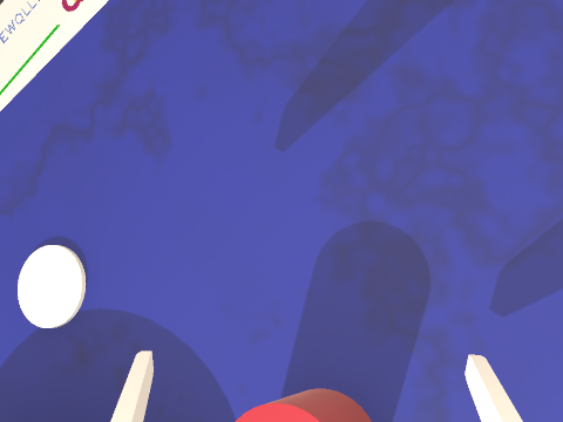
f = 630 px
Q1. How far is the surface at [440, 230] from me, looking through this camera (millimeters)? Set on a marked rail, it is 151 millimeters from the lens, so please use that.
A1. The camera is 151 millimeters from the surface at [440, 230].

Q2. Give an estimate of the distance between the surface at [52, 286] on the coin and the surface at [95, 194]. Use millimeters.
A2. Straight line: 31 millimeters.

